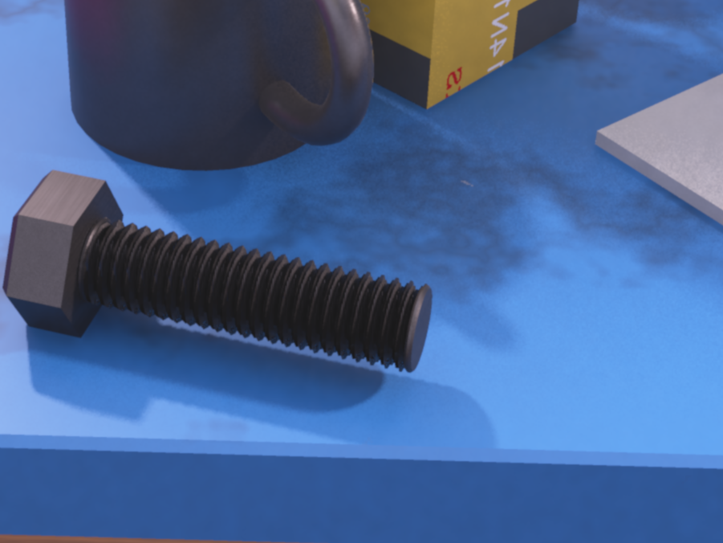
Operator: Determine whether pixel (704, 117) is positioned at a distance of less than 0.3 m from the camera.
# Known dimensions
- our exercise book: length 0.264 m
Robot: no
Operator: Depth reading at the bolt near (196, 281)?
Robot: 0.38 m
